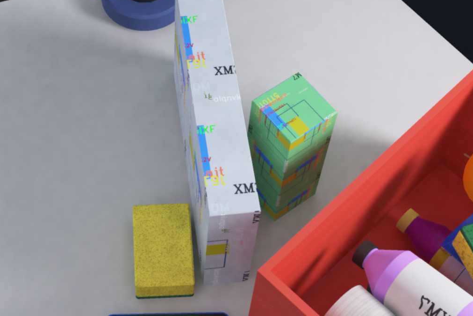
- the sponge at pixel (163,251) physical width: 70 millimetres
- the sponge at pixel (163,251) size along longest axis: 115 millimetres
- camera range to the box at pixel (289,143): 1079 millimetres
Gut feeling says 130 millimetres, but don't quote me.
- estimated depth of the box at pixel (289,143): 1079 millimetres
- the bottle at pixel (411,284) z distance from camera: 1005 millimetres
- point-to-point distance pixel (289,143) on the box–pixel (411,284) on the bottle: 201 millimetres
